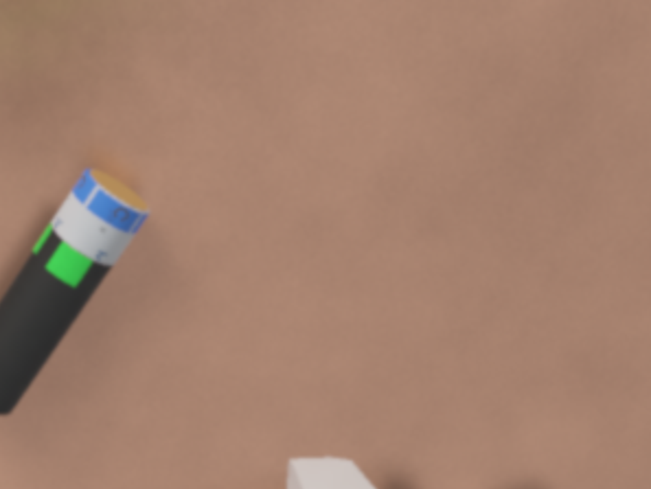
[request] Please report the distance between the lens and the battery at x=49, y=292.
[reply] 17.4cm
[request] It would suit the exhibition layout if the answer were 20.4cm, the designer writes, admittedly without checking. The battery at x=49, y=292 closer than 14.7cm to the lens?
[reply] no
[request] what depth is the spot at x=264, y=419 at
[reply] 21.2cm
